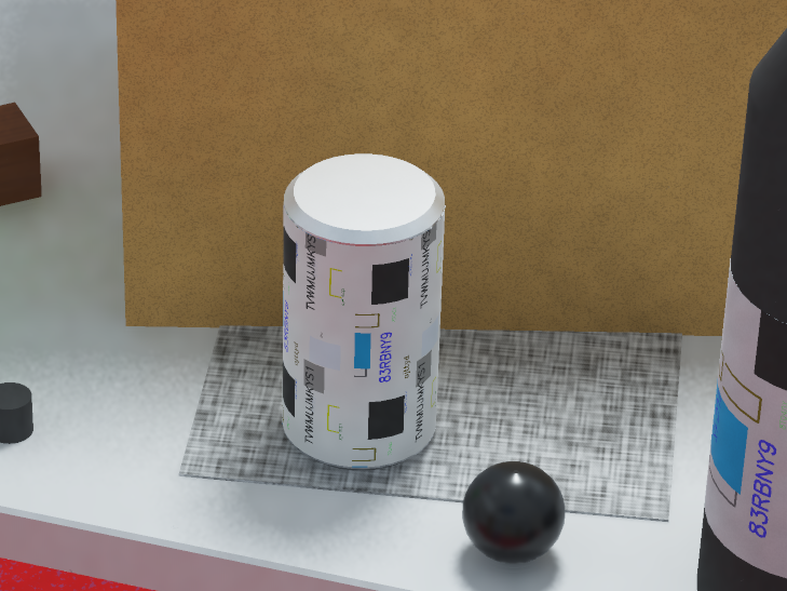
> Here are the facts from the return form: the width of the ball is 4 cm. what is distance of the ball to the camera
About 123 cm.
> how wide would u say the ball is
4 cm.
